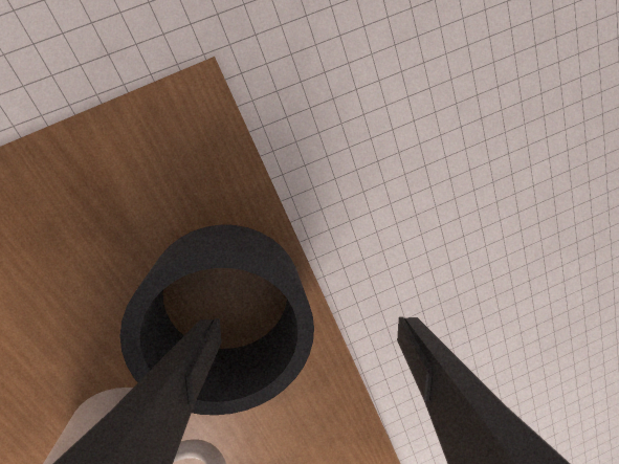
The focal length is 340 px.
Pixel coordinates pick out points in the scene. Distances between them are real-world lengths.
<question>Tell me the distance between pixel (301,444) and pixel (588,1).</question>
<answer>352 mm</answer>
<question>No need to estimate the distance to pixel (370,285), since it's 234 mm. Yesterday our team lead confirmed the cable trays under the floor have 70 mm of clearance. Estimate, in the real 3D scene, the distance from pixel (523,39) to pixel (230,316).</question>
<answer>247 mm</answer>
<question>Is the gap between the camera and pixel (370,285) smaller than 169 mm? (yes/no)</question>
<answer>No</answer>
